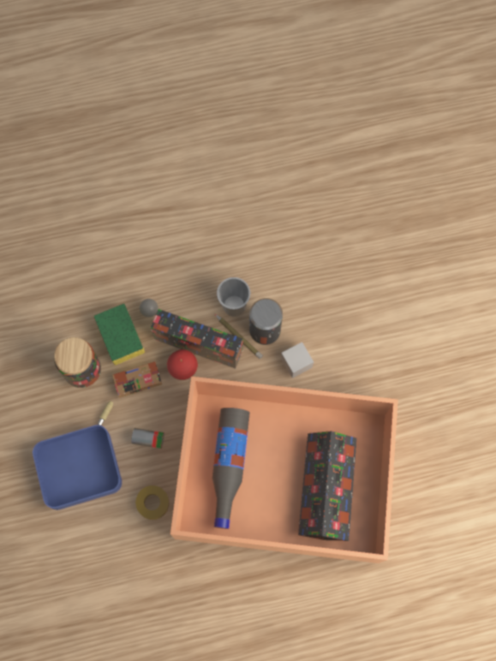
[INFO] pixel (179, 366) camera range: 1.95 meters
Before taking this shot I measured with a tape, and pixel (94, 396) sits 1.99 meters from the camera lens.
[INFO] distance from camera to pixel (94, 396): 1.99 meters
